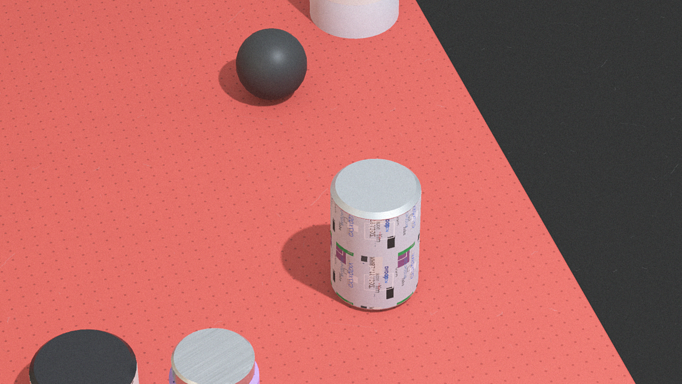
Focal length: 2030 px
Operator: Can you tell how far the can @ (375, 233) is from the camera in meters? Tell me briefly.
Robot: I'd say 1.63 m.
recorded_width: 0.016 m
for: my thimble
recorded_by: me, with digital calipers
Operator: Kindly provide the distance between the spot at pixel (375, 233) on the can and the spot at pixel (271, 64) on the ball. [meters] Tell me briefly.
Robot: Just about 0.29 m.
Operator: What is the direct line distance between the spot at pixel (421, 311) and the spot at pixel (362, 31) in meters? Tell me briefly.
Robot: Straight line: 0.38 m.
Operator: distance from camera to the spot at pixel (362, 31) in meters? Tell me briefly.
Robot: It's 1.97 m away.
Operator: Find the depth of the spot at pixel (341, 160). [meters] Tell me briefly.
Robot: The spot at pixel (341, 160) sits about 1.84 m away.
